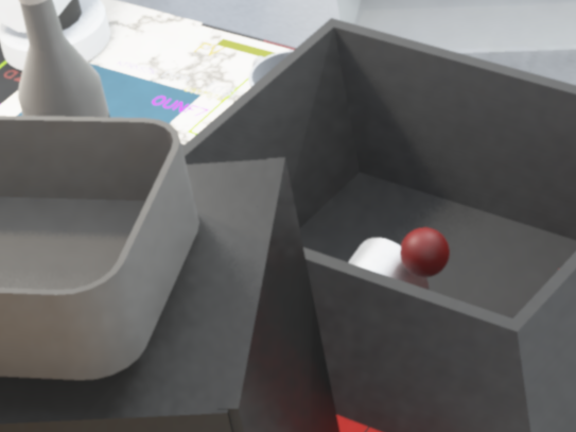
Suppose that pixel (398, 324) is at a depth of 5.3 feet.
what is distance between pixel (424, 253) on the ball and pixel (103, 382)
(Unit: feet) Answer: 1.3 feet
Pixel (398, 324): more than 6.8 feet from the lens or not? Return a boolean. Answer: false
